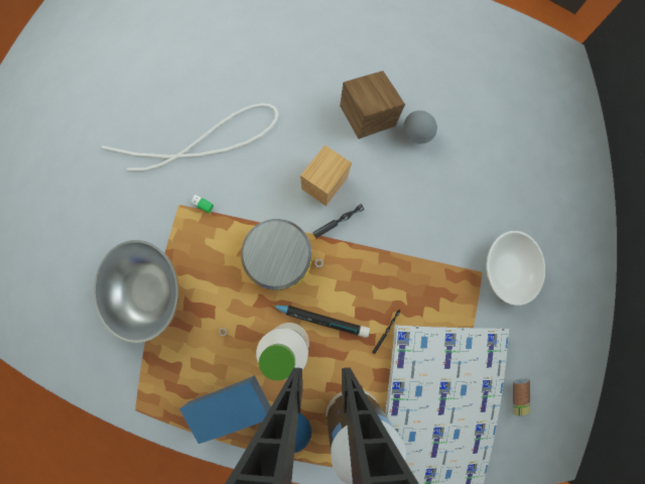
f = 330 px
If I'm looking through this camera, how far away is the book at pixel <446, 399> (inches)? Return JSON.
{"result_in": 14.8}
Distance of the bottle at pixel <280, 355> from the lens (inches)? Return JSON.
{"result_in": 10.1}
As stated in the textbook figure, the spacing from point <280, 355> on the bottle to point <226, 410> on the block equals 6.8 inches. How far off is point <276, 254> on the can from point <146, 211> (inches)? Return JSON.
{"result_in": 8.7}
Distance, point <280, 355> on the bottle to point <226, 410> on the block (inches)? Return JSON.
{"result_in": 6.8}
